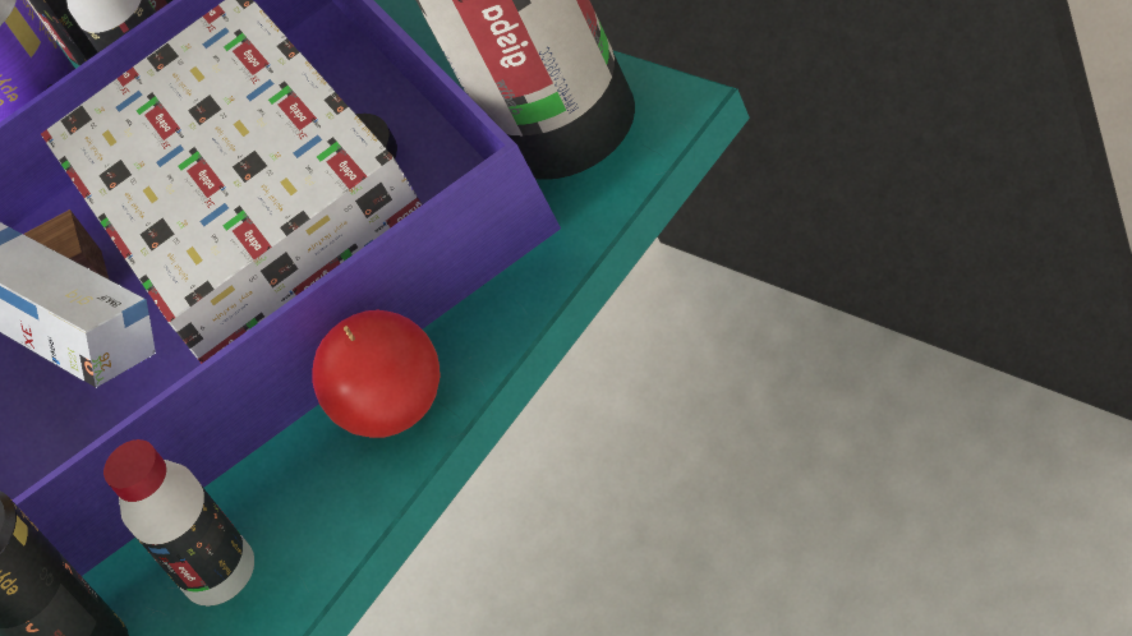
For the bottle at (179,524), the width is 42 millimeters.
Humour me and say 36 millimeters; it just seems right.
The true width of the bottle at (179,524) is 42 millimeters.
